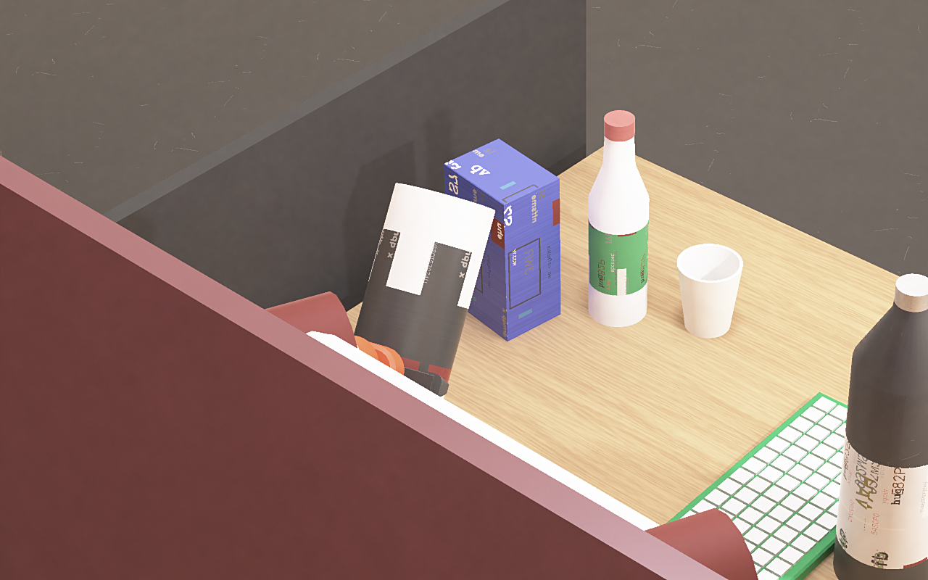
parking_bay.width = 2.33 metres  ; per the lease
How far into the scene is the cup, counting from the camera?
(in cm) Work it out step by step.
Physical span ≈ 5.8 cm
Endpoints: (679, 284), (736, 296)
Span in pixels = √((736 - 679)² + (296 - 284)²) = 58 px
Focal length ≈ 2190 px
Distance from the camera = focal length · physical span / span in pixels = 2190 · 5.8 / 58 = 219.0 cm
